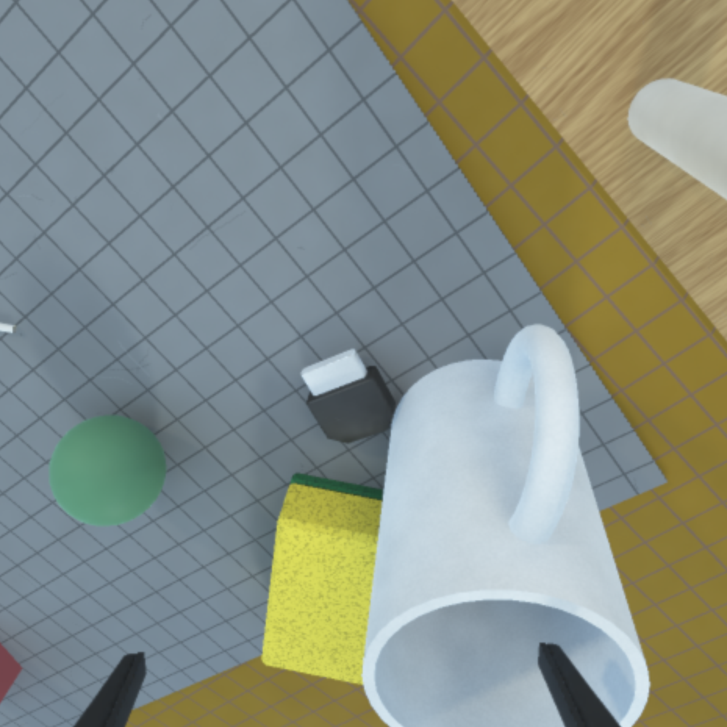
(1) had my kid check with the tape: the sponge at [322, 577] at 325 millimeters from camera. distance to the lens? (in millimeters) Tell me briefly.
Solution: From what you told me, 325 millimeters.
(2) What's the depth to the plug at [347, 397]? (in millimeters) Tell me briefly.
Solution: That's 300 millimeters.
